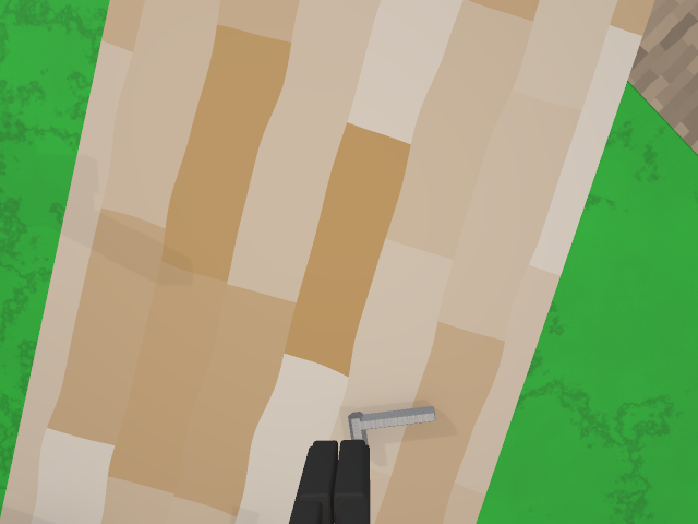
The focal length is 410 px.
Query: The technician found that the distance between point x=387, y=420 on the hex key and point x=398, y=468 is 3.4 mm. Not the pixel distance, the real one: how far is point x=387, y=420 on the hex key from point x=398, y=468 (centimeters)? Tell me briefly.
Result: That 3.4 mm doesn't fit this picture. I'd estimate 3.4 cm.
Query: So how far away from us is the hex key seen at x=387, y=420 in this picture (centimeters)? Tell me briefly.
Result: Its depth is about 22.2 cm.
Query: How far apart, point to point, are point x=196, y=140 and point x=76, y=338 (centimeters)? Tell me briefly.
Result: My estimate is 13.1 cm.
